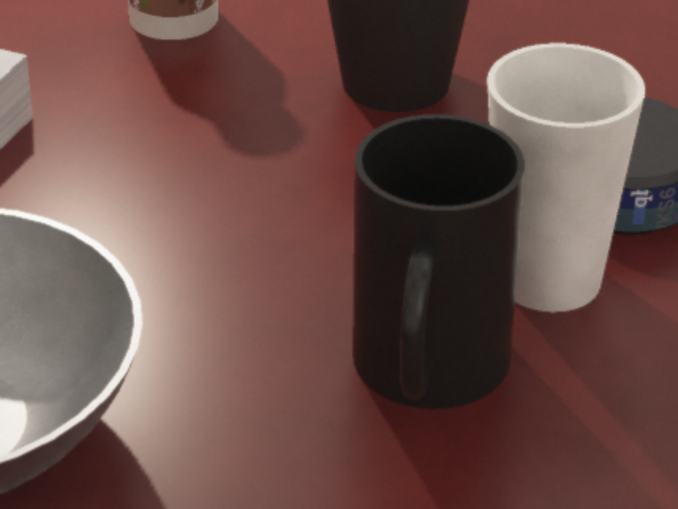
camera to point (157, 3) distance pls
Roughly 105.8 centimeters.
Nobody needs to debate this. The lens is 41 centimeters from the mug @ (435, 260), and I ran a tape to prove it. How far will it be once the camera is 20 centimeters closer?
21 centimeters.
